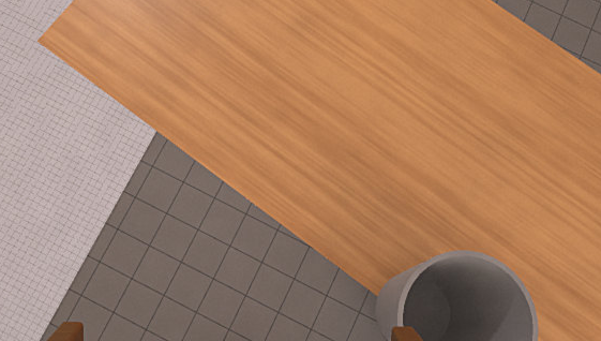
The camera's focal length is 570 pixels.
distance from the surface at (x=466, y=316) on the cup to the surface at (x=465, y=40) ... 21.3 cm
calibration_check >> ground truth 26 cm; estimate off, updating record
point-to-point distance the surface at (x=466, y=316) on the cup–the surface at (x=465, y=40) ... 26 cm
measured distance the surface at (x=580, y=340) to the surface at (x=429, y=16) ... 32.3 cm
